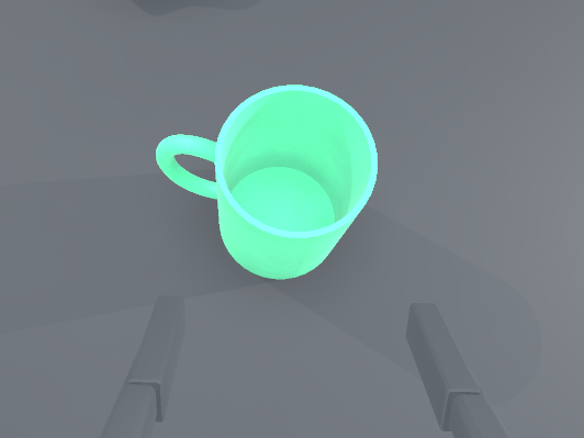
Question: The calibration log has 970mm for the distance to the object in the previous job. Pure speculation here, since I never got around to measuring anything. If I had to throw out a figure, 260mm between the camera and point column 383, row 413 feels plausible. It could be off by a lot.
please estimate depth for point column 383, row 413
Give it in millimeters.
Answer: 363 mm.

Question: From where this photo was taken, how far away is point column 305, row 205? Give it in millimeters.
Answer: 389 mm.

